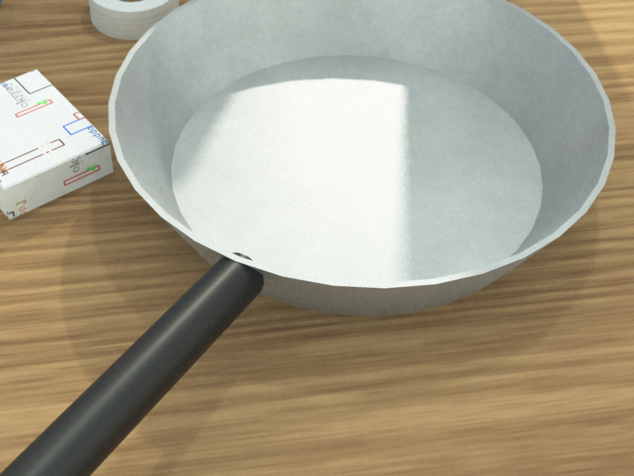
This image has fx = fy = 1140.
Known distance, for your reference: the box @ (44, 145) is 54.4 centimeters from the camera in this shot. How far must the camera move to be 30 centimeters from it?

It works out to 24.4 centimeters.

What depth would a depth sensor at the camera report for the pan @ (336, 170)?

Depth: 56.4 centimeters.

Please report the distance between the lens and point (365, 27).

The depth is 62.7 centimeters.

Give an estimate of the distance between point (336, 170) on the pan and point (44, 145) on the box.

14.2 centimeters

